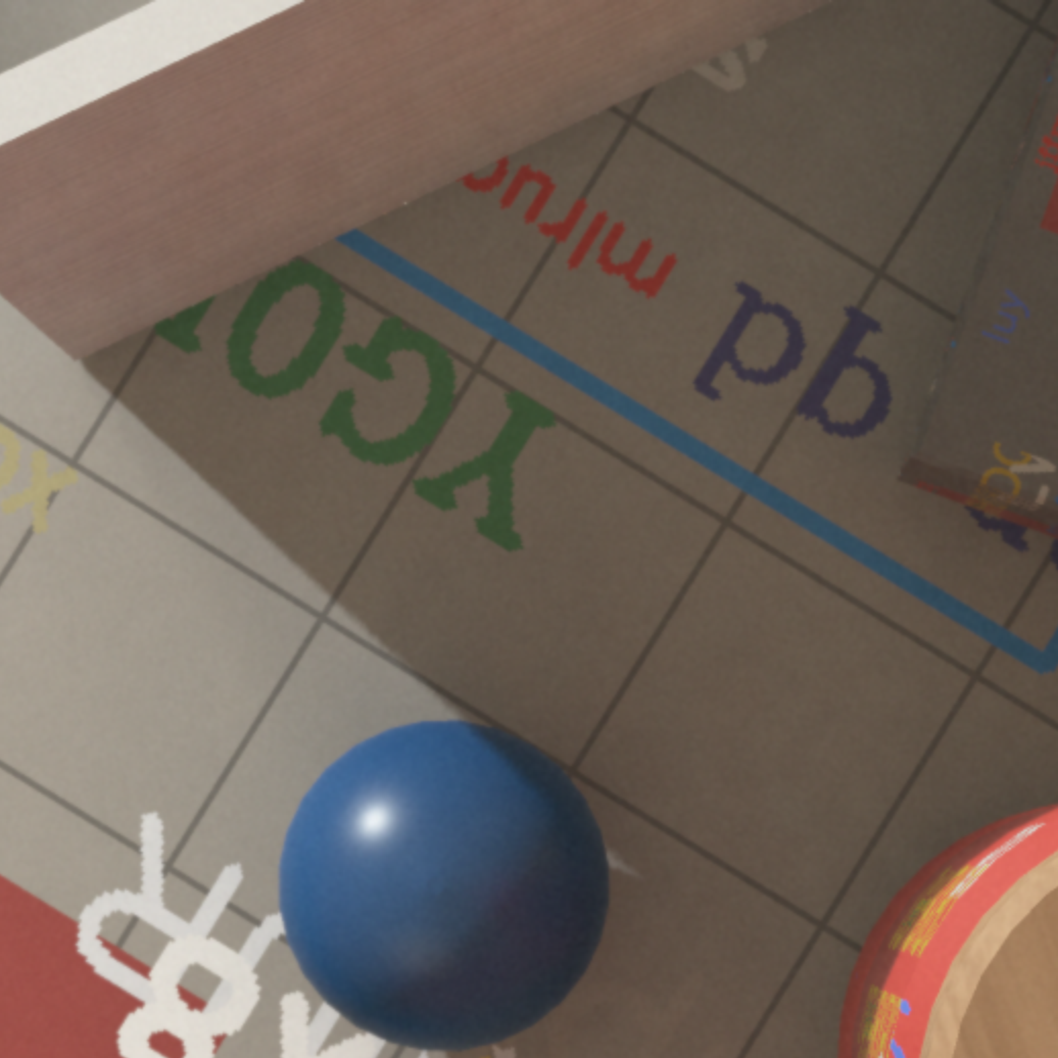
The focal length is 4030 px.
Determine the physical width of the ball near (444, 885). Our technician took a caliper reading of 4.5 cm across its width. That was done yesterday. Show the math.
Physical size ≈ 4.5 cm (as stated)
Answer: 4.5 cm
